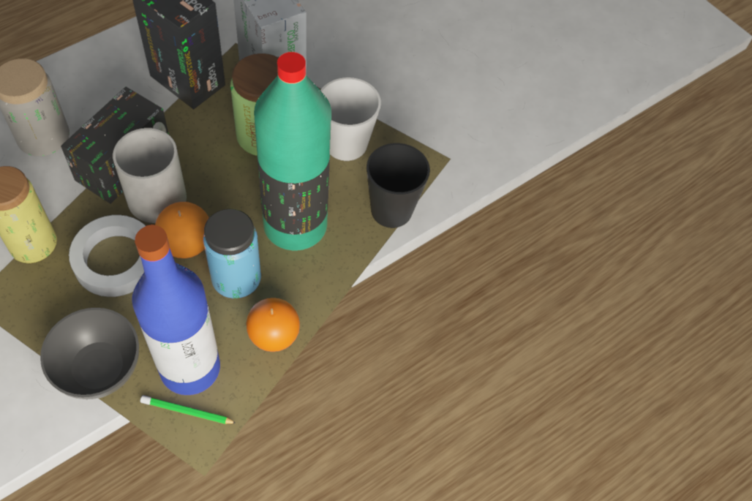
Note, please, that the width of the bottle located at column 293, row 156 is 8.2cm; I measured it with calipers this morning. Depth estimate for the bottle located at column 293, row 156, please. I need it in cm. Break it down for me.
Real size ≈ 8.2 cm, as given
Edge pixels: (257, 151), (329, 151)
Size in pixels = 329 - 257 = 72 px
Focal length ≈ 850 px
Depth = focal length × real size / size in pixels = 850 × 8.2 / 72 = 96.8 cm
